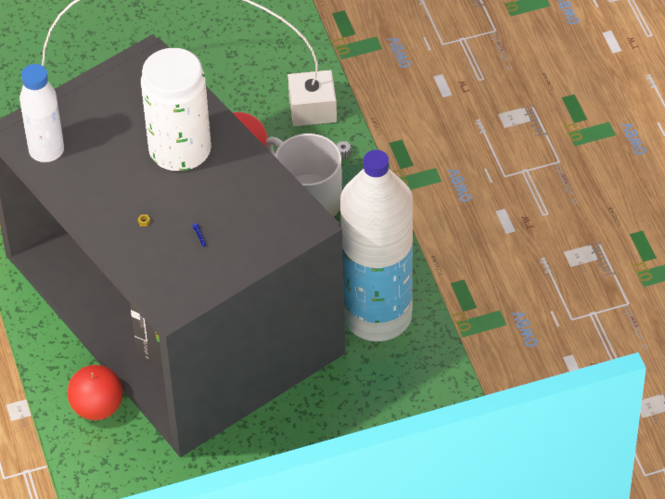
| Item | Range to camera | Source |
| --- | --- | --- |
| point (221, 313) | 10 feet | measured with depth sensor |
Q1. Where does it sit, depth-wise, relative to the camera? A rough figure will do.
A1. 10 feet

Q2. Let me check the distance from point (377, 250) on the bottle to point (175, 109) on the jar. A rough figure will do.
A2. roughly 1 foot

